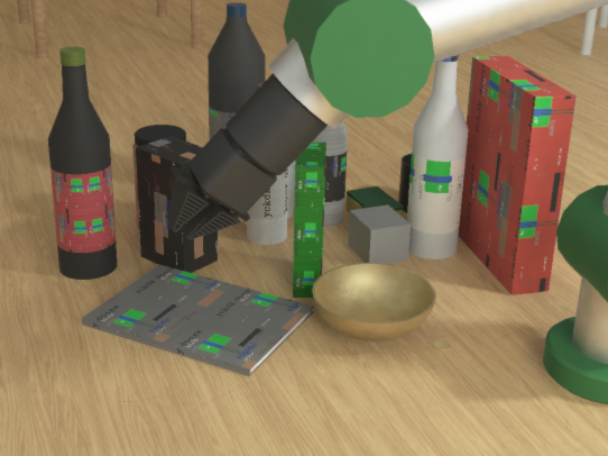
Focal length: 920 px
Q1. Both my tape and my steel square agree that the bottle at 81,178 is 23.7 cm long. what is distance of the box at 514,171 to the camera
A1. 92.9 cm

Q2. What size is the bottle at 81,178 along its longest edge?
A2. 23.7 cm

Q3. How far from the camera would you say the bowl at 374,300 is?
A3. 92 cm

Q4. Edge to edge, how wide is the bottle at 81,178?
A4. 5.6 cm

